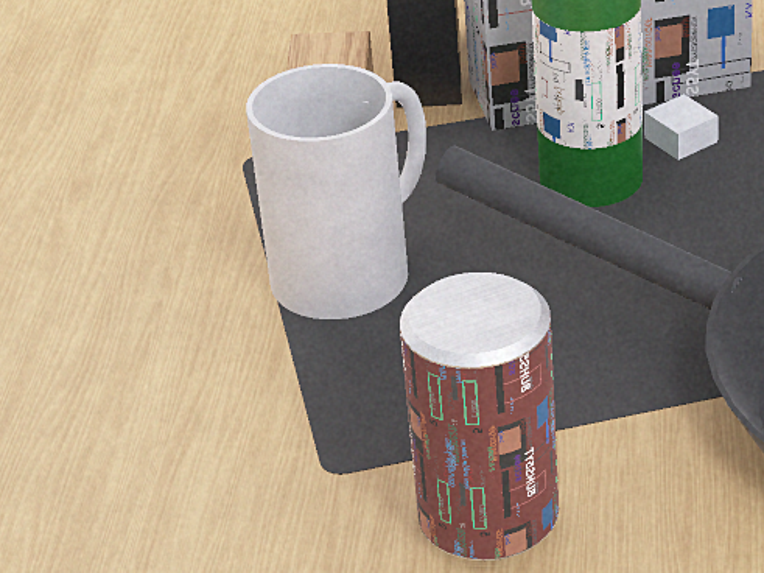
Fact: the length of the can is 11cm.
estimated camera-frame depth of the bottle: 93.4cm
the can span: 11cm
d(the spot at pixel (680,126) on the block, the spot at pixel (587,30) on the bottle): 10.2cm
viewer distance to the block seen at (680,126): 101.8cm
